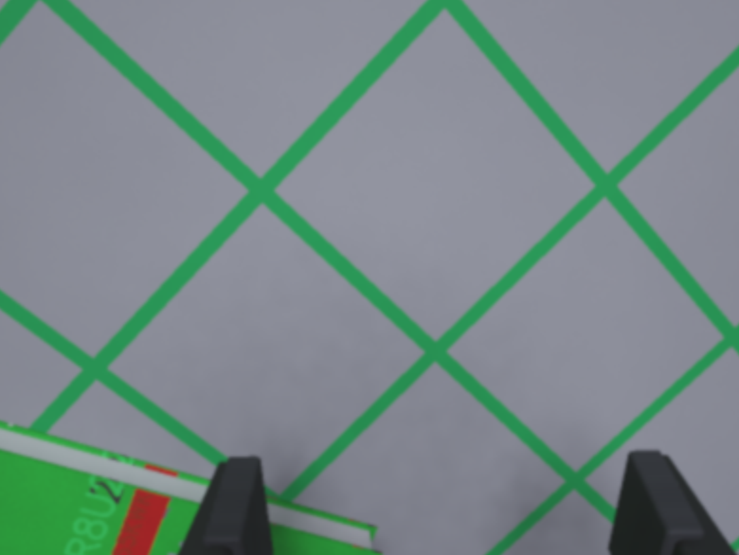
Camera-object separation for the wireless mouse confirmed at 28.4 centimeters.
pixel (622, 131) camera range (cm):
15.5
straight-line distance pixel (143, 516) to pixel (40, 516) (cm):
2.2
